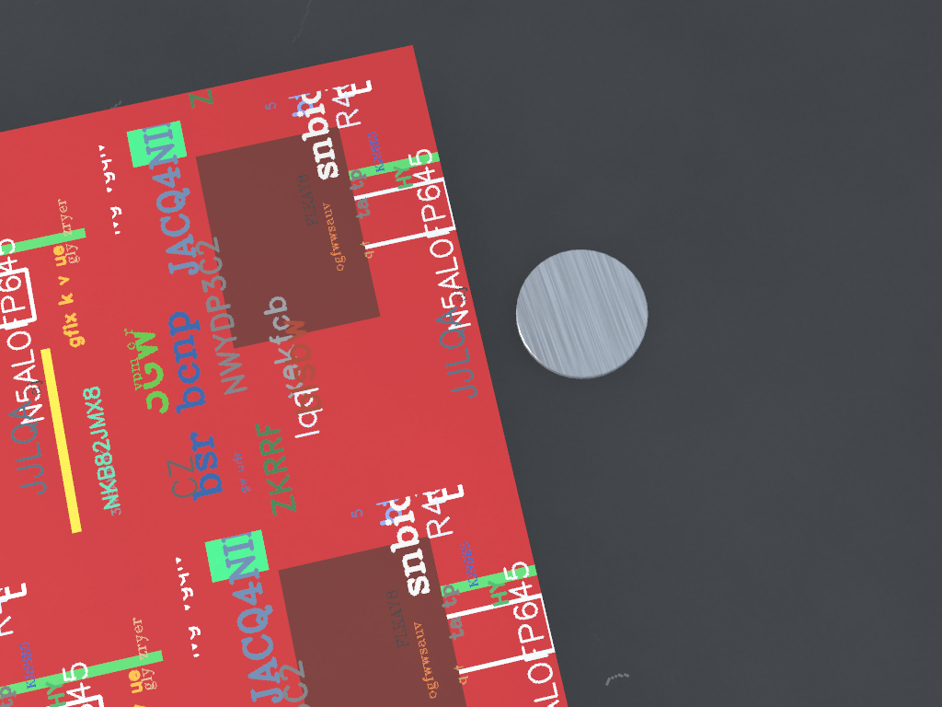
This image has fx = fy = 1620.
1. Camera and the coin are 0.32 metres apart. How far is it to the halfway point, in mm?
160 mm
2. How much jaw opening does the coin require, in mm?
26 mm
